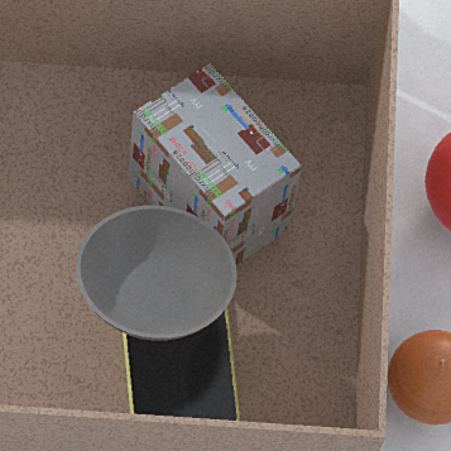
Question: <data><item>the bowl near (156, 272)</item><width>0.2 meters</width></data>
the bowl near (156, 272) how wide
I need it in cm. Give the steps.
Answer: Physical size ≈ 20.0 cm (as stated)
So the width is 20.0 cm.
